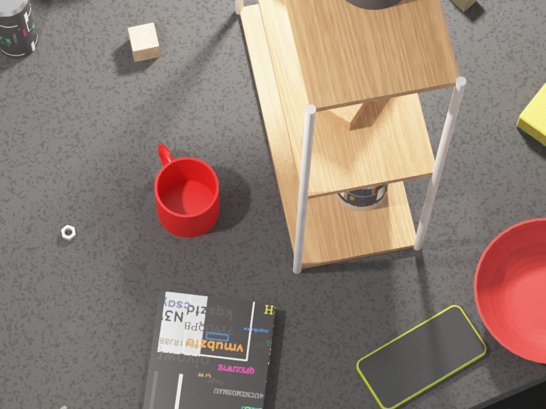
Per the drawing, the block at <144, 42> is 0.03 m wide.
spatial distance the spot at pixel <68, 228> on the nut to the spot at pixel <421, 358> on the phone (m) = 0.4
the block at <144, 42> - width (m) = 0.03
